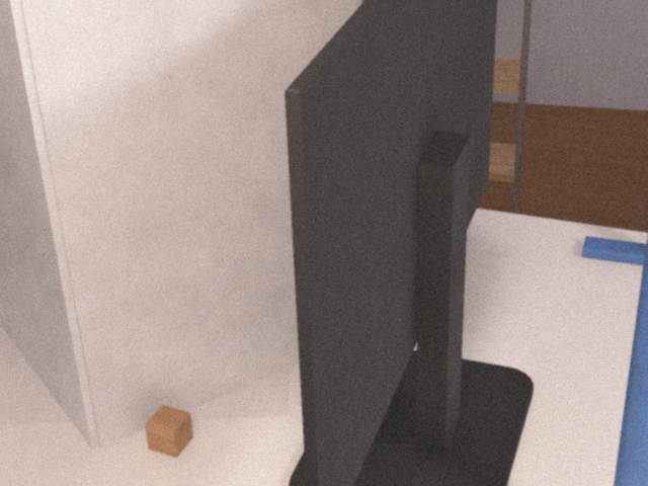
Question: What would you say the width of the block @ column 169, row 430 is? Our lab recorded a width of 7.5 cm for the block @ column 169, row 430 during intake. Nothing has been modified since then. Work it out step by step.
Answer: True size = 7.5 cm (as stated)
No estimate is needed, so the answer is 7.5 cm.
